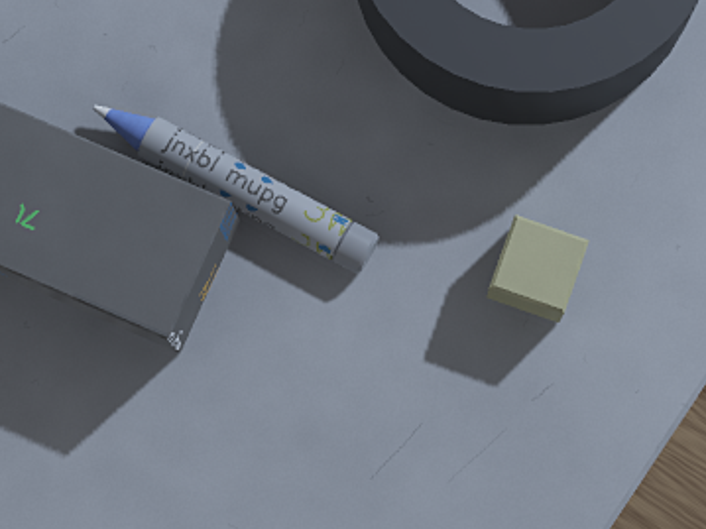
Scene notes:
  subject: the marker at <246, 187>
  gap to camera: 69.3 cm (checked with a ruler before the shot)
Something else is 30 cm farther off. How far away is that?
99.3 cm
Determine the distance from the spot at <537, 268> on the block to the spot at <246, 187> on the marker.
9.6 cm
